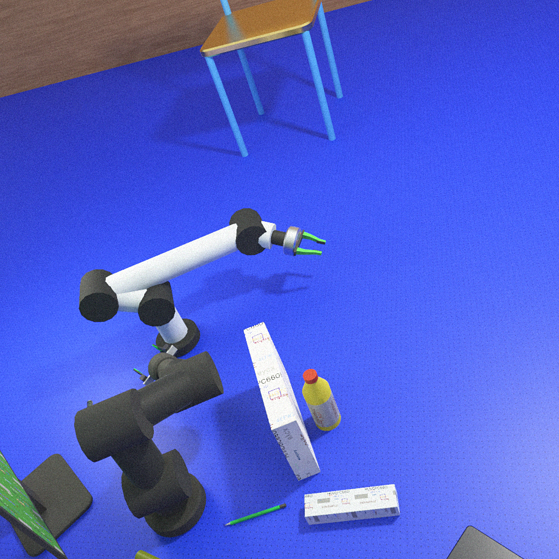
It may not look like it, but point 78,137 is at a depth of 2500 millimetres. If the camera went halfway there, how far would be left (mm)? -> 1250
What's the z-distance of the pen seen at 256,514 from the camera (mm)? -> 905
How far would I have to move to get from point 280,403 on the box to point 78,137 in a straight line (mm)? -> 2053
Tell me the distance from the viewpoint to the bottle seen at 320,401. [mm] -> 933
